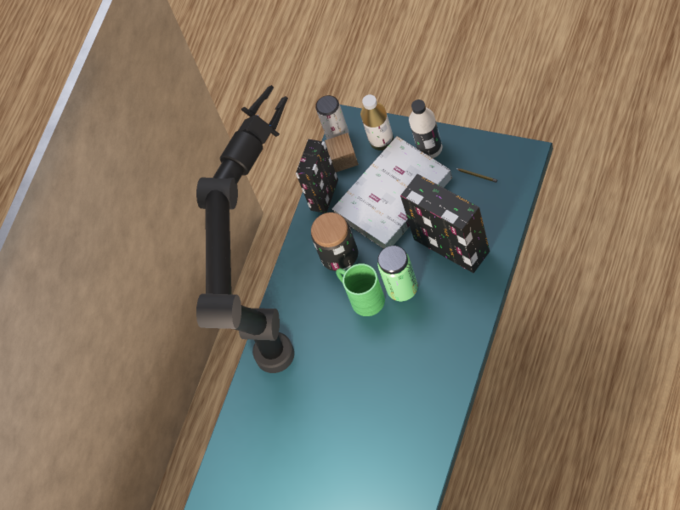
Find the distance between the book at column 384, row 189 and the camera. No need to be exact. 13 ft
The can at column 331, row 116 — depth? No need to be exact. 13 ft
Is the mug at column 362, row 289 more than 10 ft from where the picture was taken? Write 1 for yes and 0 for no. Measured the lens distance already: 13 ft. 1
